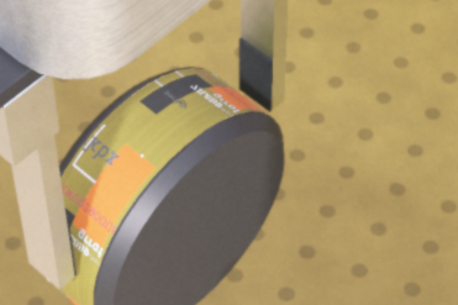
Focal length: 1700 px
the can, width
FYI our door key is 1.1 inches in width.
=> The can measures 3.2 inches across.
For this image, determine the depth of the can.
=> The can sits 19.7 inches from the camera.
